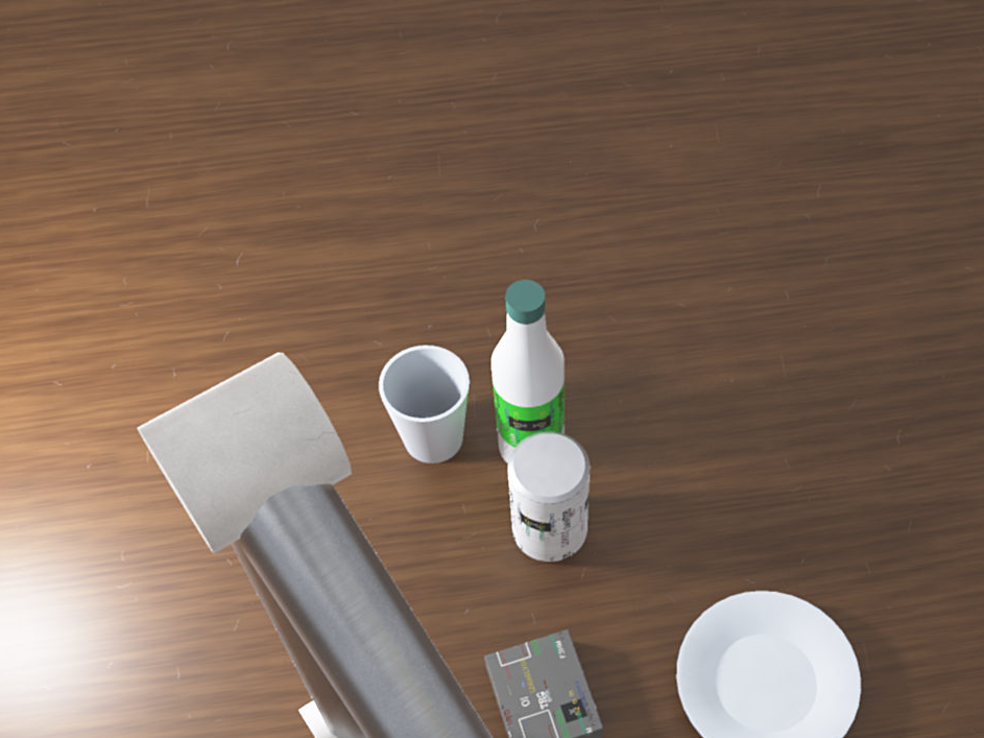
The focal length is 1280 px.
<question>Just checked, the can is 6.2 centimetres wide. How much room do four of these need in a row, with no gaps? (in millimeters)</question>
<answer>248 mm</answer>
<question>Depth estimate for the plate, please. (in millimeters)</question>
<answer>1071 mm</answer>
